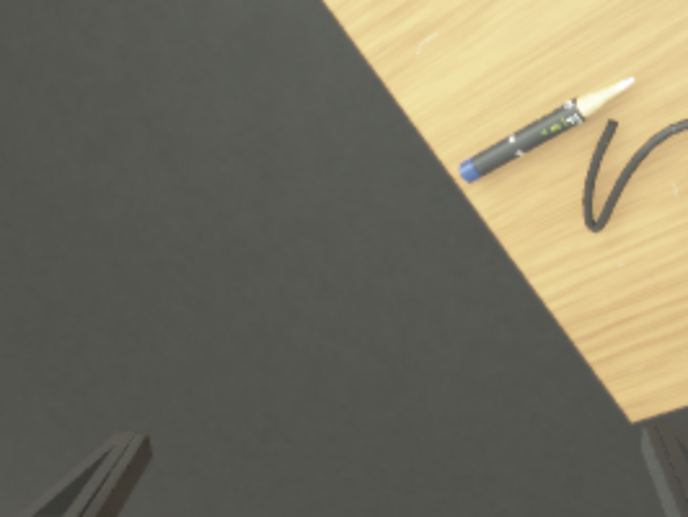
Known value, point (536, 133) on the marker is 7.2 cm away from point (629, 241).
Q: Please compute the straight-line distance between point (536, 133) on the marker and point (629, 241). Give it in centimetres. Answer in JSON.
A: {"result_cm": 7.2}
